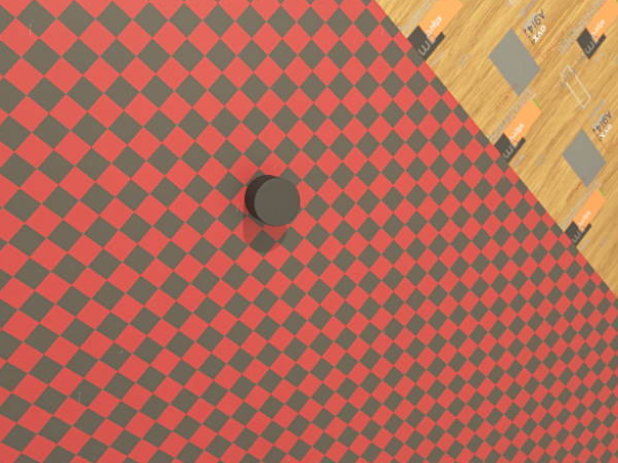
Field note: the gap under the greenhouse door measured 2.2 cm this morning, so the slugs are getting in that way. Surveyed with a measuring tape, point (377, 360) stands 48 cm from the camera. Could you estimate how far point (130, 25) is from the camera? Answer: 35.8 cm
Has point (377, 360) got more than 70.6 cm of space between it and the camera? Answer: No
